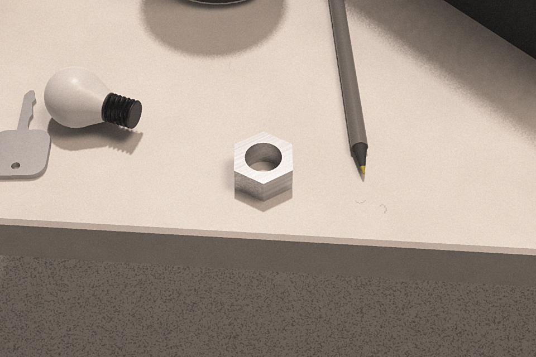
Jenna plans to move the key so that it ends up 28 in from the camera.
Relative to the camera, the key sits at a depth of 15 in.
